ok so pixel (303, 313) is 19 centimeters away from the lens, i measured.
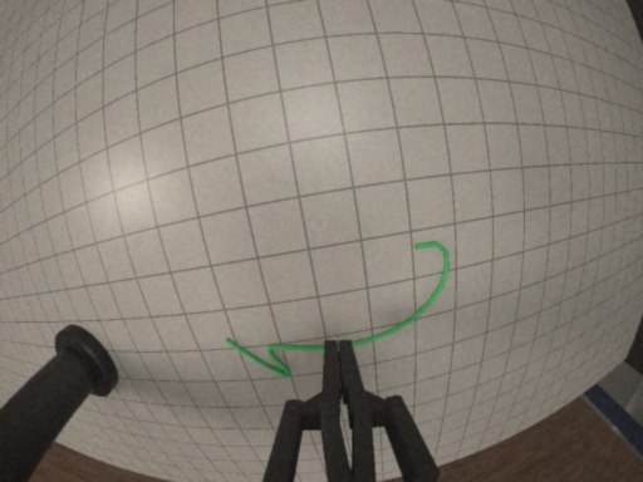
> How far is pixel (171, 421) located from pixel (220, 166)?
It comes to 27 centimeters.
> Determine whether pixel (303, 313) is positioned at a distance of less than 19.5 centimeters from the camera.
yep
